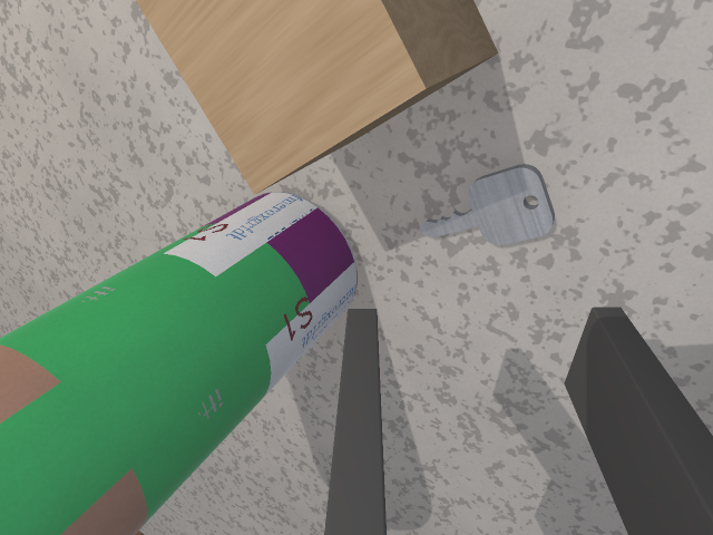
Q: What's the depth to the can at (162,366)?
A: 10.7 centimetres
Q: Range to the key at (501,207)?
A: 13.6 centimetres
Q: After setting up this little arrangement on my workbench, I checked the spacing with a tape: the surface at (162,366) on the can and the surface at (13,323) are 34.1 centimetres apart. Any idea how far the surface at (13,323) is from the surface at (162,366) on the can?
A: 34.1 centimetres
